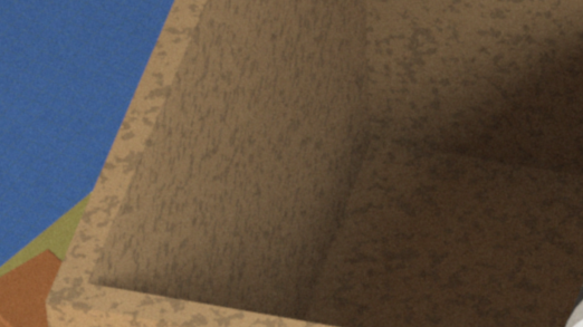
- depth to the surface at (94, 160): 9.5 ft
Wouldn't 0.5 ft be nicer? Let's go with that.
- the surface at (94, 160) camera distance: 9.5 ft
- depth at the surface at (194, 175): 4.3 ft
